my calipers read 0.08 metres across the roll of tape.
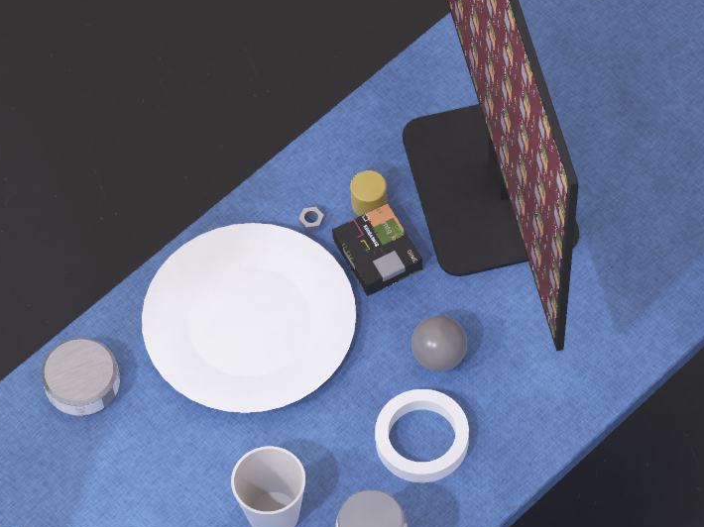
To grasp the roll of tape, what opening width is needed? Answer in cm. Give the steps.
Actual size = 8.0 cm, as given
There's nothing to calculate: the width is 8.0 cm.
